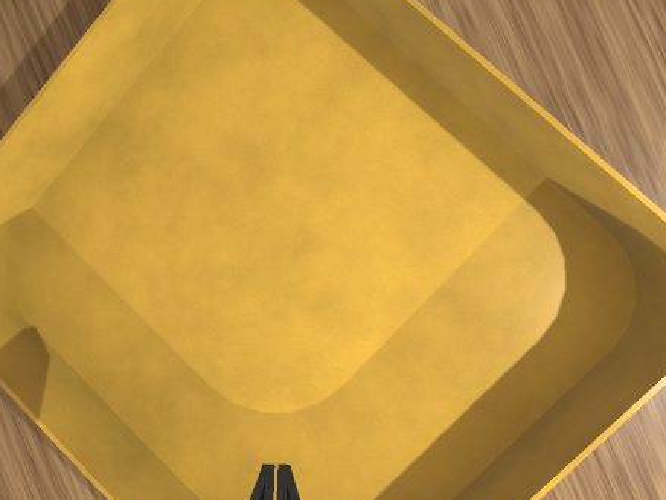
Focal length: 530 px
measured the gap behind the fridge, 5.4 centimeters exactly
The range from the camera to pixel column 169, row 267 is 28.7 centimeters.
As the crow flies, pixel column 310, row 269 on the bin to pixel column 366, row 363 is 5.8 centimeters.
